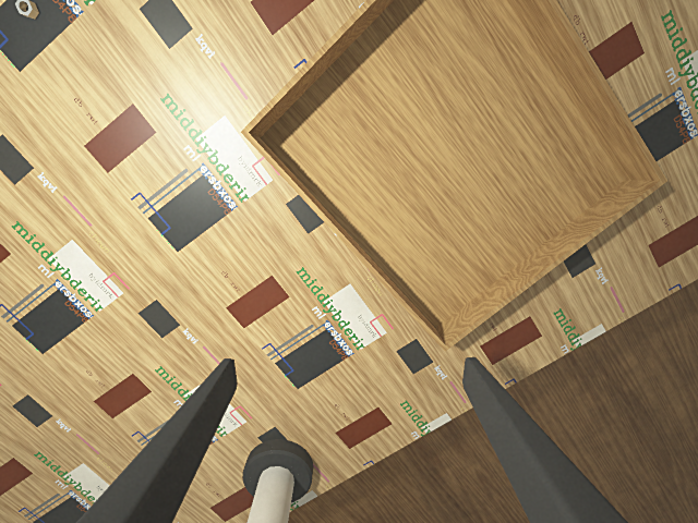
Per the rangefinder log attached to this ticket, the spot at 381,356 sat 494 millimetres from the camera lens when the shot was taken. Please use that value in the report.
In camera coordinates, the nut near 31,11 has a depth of 363 millimetres.
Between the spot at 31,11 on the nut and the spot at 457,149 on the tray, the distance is 525 millimetres.
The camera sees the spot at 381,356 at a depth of 494 millimetres.
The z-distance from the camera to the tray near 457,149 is 413 millimetres.
